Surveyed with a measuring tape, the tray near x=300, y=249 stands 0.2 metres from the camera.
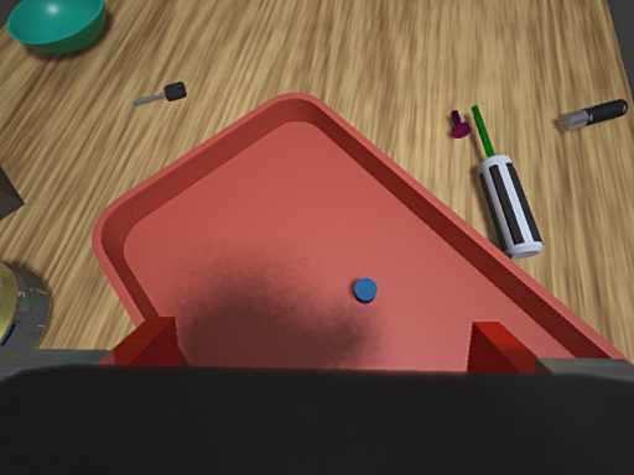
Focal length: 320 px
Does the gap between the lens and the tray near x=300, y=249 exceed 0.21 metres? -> No.
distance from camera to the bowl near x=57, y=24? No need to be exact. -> The camera is 0.3 metres from the bowl near x=57, y=24.
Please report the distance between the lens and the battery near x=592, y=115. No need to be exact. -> The camera is 0.22 metres from the battery near x=592, y=115.
